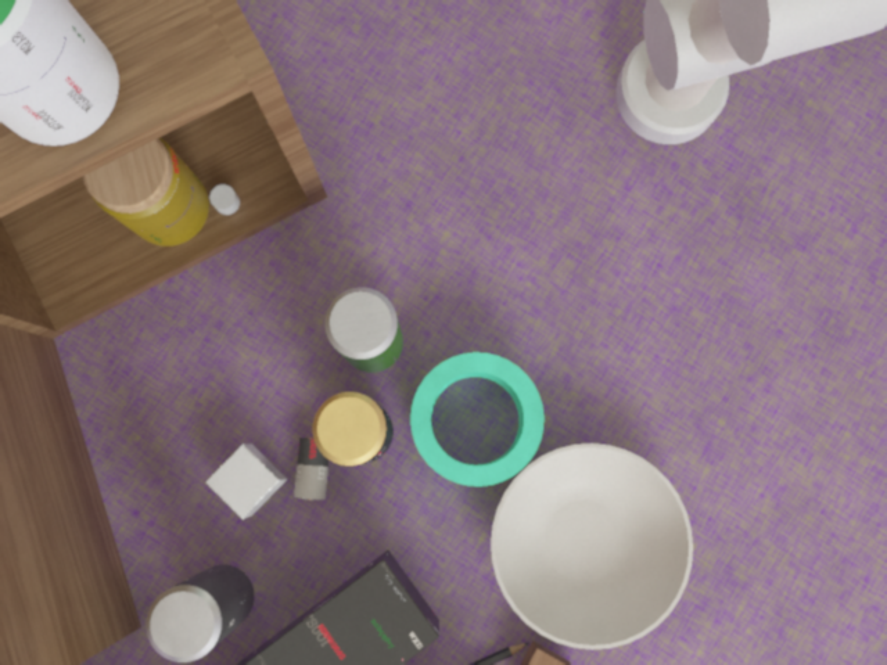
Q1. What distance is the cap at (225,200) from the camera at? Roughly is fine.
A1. 82cm

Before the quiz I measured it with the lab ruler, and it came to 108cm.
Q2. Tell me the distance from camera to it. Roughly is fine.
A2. 108cm

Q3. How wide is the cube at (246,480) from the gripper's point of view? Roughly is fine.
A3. 6cm

